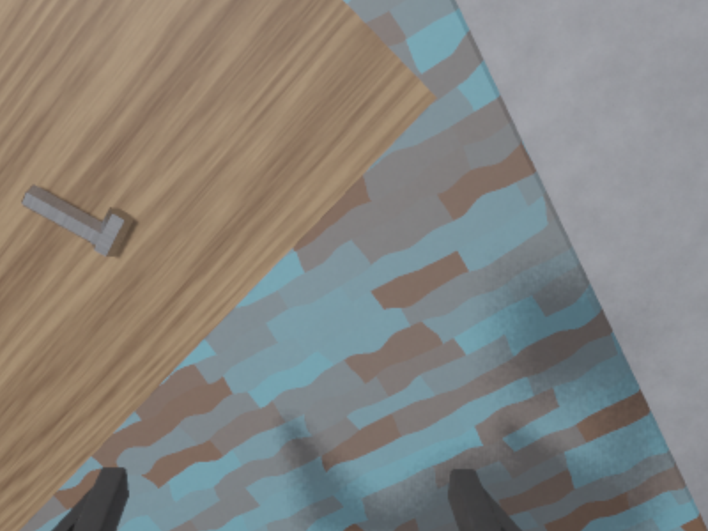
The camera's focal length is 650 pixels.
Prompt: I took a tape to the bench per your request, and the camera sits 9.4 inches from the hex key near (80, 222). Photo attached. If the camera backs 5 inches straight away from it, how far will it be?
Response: 14.4 inches

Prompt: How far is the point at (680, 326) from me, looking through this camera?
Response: Around 52.2 inches

